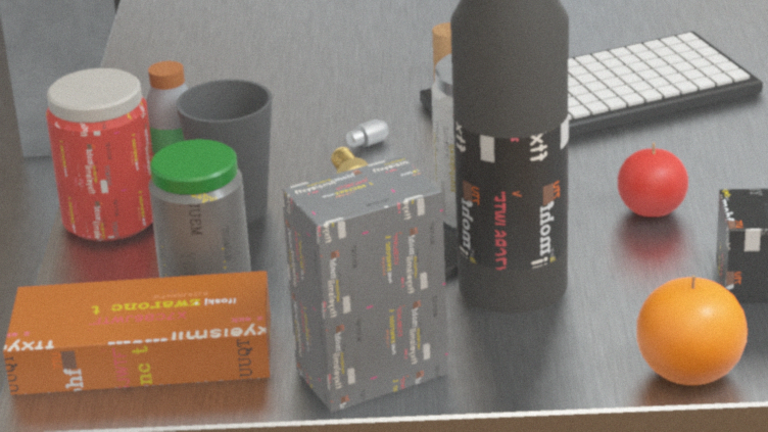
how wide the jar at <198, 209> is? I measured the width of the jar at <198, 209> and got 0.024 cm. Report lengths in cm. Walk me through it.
0.024 cm can't be right, so I'll go by the picture.
Depth: about 144.8 cm
Opposite edges: (152, 212), (244, 203)
Apparent span = sqrt((244 - 152)^2 + (212 - 203)^2) = 92 px
Focal length: about 1850 px
Actual span = depth * apparent span / focal length = 144.8 * 92 / 1850 = 7.2 cm
